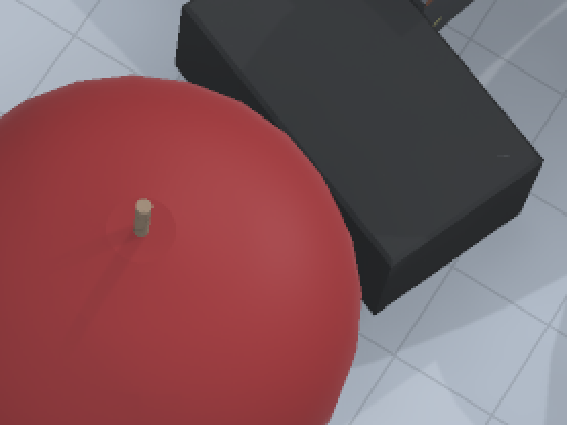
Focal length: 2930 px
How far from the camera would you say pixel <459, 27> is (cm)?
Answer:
56 centimetres
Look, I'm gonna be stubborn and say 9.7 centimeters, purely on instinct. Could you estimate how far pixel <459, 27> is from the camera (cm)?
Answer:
56 centimetres
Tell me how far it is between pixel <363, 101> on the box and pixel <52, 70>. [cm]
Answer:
6.4 centimetres
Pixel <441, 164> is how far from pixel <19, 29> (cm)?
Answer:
8.8 centimetres
